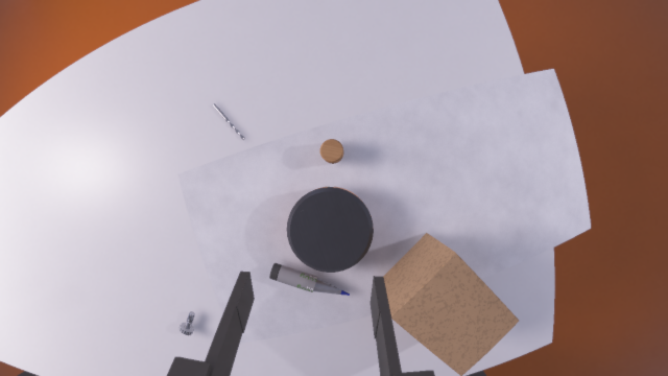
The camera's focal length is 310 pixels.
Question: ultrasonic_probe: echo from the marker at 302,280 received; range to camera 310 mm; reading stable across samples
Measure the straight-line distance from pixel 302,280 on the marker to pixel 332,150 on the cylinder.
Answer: 136 mm

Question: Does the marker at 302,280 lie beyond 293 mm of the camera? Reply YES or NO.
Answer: YES

